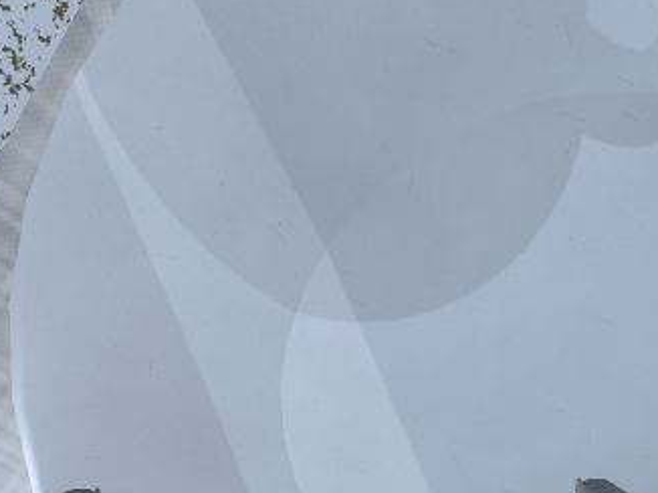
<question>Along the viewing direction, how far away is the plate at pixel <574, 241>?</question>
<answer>about 12.8 centimeters</answer>
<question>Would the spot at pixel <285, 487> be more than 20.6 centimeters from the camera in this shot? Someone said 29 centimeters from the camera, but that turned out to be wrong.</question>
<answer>no</answer>
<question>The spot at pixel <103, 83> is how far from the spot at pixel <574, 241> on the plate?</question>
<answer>about 9.7 centimeters</answer>
